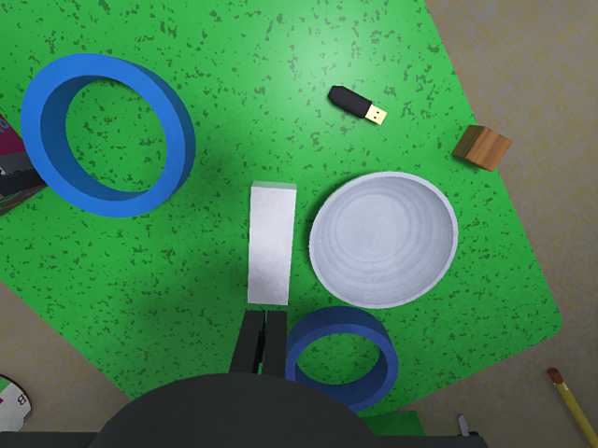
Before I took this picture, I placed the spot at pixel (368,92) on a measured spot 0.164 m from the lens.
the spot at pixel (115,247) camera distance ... 0.19 m
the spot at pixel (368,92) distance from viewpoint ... 0.164 m
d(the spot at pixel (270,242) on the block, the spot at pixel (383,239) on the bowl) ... 0.064 m
